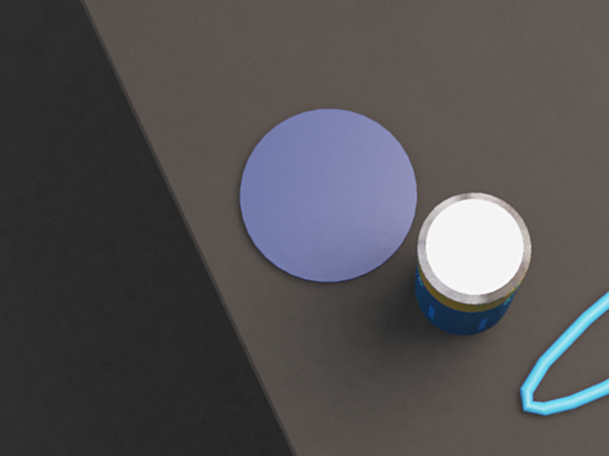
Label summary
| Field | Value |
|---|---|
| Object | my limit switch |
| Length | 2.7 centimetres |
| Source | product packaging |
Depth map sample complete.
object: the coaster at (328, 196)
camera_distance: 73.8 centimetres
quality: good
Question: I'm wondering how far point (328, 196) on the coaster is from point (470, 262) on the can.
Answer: Straight line: 12.9 centimetres.

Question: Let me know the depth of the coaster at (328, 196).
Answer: The camera is 73.8 centimetres from the coaster at (328, 196).

